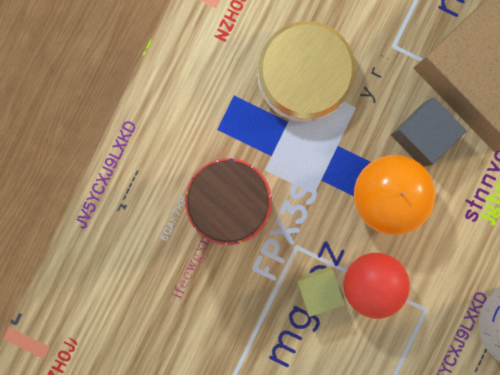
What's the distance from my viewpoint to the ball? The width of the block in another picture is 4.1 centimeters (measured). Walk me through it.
Real size ≈ 5.5 cm
Endpoints: (344, 285), (409, 285)
Apparent size = 409 - 344 = 65 px
Focal length ≈ 750 px
Distance = focal length · real size / apparent size = 750 · 5.5 / 65 = 63.5 cm
